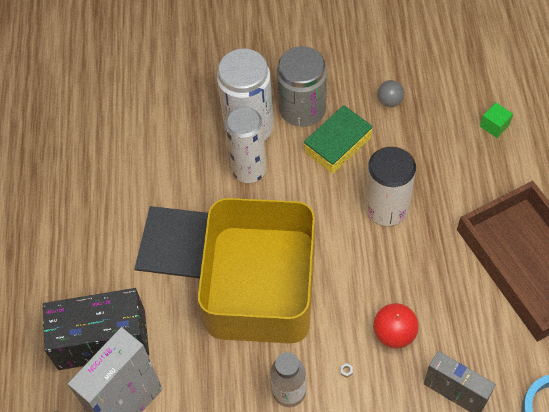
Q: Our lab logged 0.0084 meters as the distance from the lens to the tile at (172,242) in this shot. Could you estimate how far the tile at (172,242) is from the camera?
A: About 1.39 meters, going by the photo. Is 0.0084 meters a typo?
